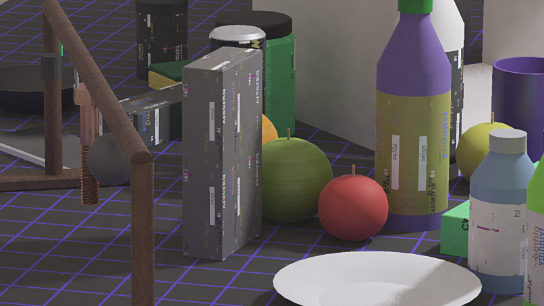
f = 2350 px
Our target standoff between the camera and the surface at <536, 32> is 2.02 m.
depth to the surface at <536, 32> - 2.55 m
